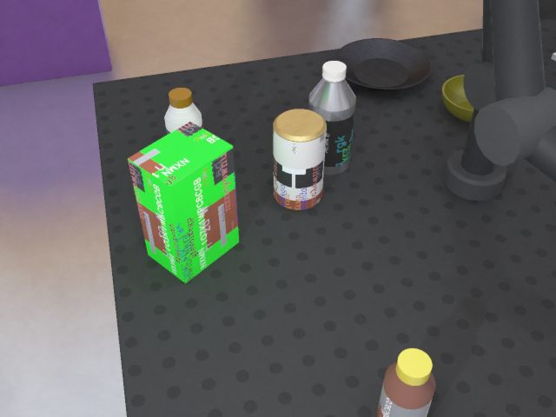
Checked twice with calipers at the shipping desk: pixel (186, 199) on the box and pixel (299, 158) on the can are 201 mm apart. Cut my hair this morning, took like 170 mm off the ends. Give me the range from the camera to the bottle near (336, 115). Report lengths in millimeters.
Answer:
Roughly 982 mm
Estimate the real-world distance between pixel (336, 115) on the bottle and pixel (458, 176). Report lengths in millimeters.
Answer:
Roughly 219 mm
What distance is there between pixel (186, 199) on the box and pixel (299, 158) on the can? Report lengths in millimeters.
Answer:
201 mm
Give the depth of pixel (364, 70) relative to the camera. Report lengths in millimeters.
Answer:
Roughly 1298 mm
